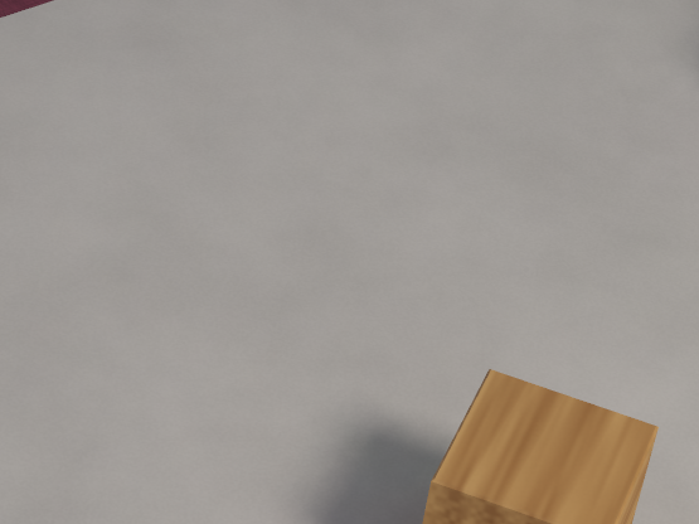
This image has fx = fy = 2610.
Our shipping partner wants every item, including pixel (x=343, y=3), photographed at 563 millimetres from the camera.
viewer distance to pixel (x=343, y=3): 736 millimetres
